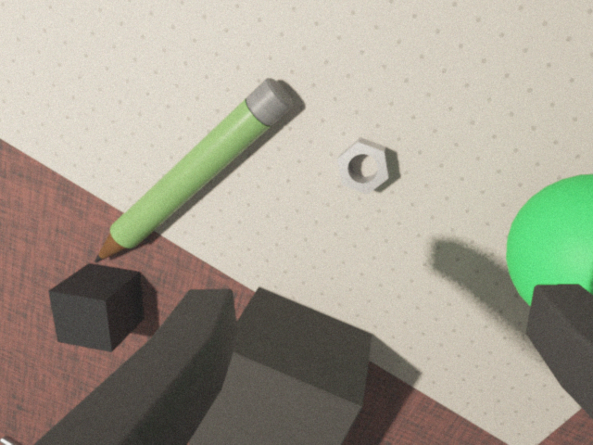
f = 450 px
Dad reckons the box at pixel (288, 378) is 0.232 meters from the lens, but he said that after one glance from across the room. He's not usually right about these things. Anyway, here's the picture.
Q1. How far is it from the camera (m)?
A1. 0.178

